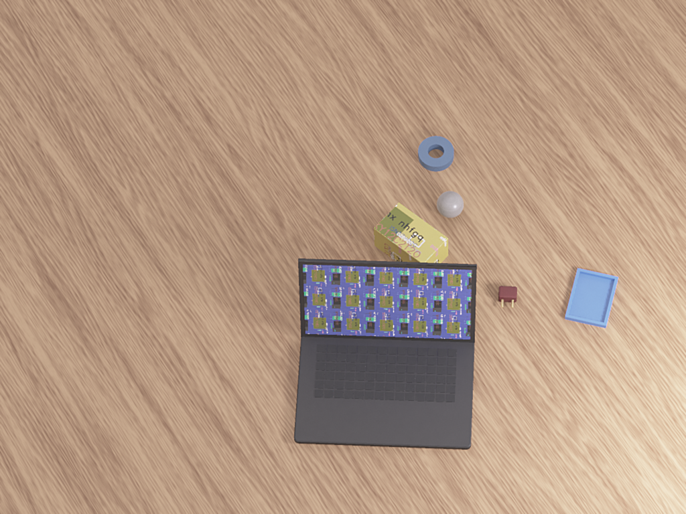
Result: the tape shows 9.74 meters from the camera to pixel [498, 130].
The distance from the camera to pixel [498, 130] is 9.74 meters.
